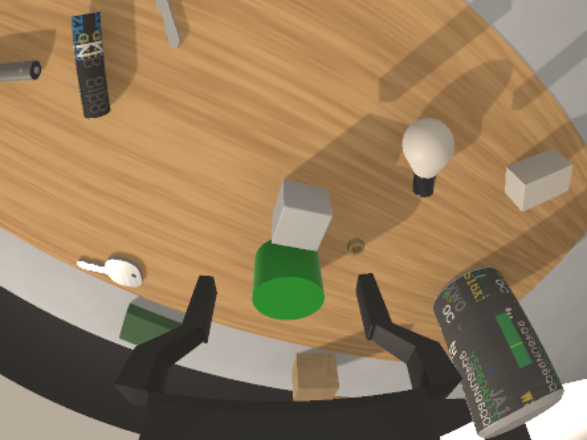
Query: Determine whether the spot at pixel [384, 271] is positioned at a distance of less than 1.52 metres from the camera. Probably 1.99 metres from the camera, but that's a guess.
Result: Yes.
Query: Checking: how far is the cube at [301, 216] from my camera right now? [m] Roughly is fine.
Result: 0.15 metres.
